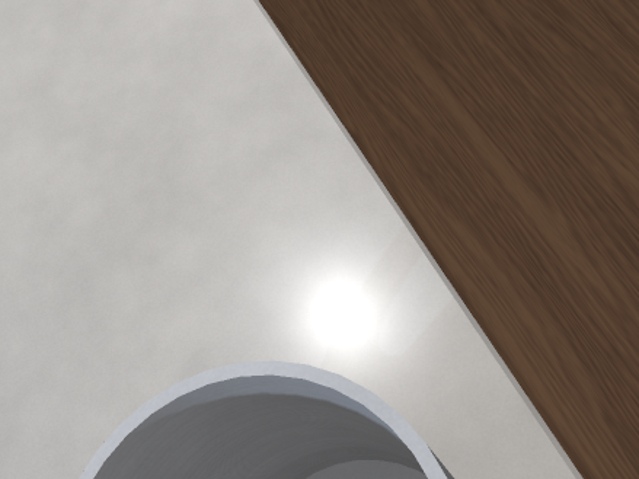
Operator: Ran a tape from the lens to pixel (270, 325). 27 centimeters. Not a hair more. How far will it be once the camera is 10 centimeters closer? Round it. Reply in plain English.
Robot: That would be 17 centimeters.
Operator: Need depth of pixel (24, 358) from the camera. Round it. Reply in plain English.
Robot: 29 centimeters.
